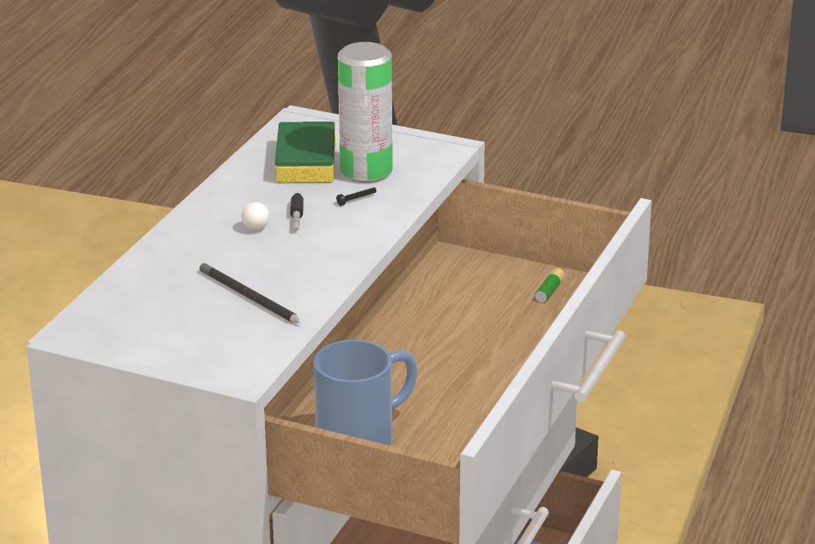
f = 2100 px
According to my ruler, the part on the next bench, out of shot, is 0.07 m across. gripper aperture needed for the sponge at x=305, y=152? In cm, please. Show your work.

Depth ≈ 211.4 cm
Opposite edges: (276, 152), (334, 152)
Apparent size = 334 − 276 = 58 px
True size = depth × apparent size / focal length = 211.4 × 58 / 2100 = 5.8 cm
